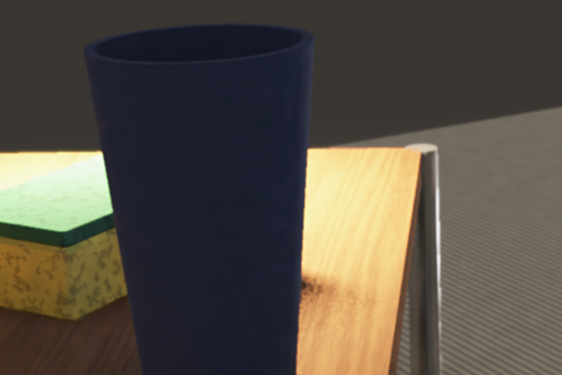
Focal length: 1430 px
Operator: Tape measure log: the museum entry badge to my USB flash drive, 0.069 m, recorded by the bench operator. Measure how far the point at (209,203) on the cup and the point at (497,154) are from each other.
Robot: About 5.438 m.
